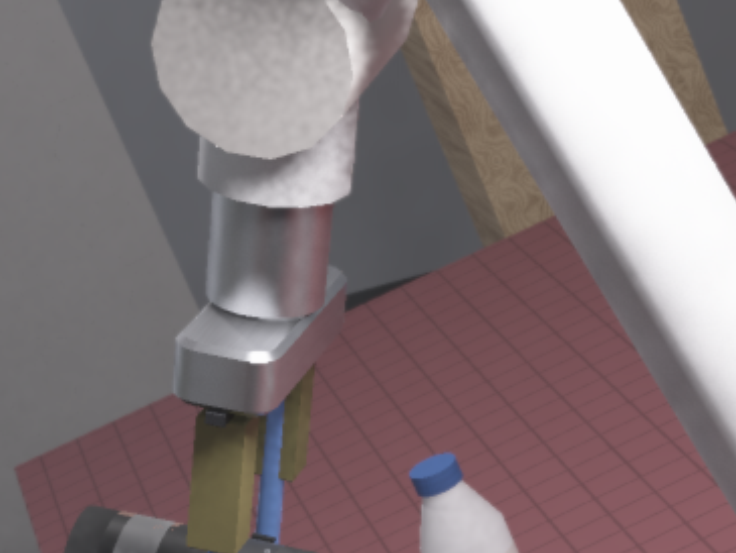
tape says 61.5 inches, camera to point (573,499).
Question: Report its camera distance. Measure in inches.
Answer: 61.5 inches

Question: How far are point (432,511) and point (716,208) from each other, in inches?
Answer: about 18.8 inches

